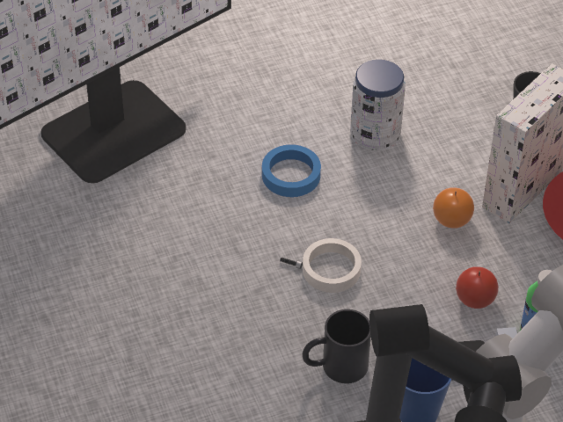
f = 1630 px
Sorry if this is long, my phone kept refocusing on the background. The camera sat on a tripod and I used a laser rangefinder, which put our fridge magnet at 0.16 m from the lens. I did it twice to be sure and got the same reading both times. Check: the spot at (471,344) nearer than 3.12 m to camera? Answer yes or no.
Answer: yes
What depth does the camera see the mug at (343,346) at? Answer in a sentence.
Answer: The camera is separated from the mug at (343,346) by 2.47 m.
